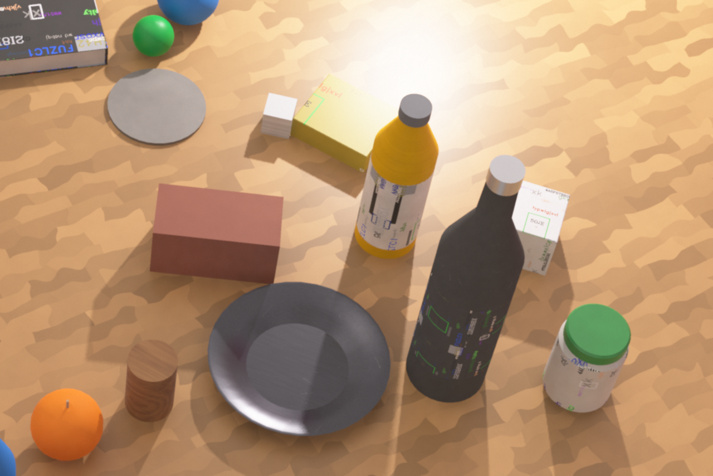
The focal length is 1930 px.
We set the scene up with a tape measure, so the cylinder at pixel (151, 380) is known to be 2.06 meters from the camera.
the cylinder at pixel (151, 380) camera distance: 2.06 meters
